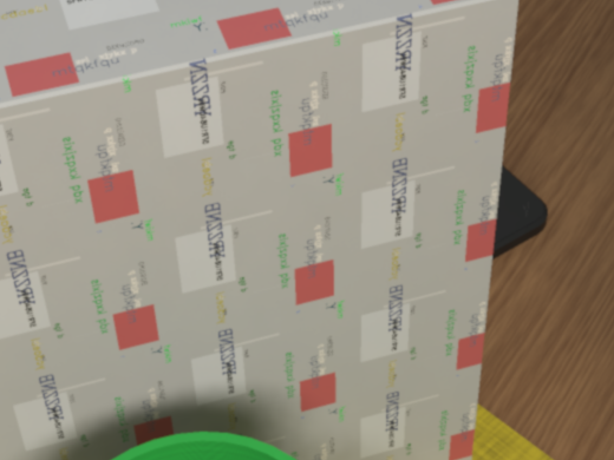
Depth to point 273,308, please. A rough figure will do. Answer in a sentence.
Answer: The depth is 0.42 m.
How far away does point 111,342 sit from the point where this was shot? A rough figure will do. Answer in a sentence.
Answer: It's roughly 0.41 m from the lens.
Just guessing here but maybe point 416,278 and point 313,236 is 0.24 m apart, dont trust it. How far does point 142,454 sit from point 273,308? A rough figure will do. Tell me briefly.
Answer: About 0.06 m, straight-line.
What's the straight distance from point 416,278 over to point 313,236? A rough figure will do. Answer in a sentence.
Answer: My estimate is 0.04 m.
